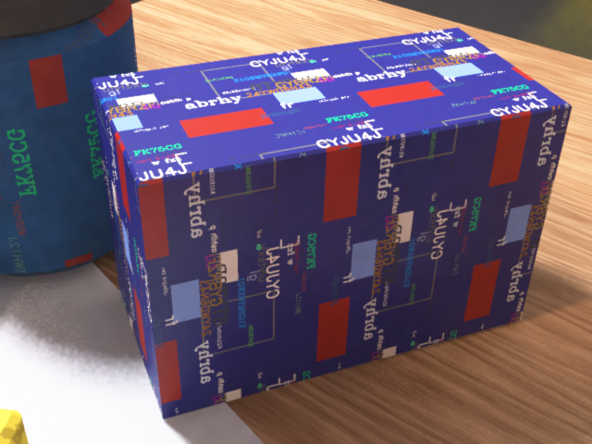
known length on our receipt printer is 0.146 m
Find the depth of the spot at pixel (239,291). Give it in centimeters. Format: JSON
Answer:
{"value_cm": 21.8}
